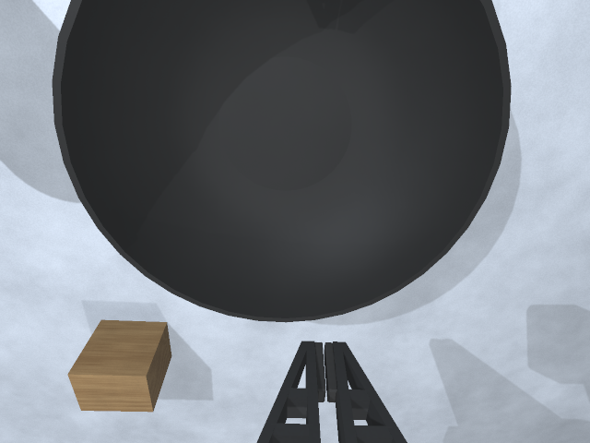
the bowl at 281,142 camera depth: 7.8 inches.
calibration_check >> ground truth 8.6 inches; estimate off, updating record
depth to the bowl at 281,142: 8.6 inches.
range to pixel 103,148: 7 inches.
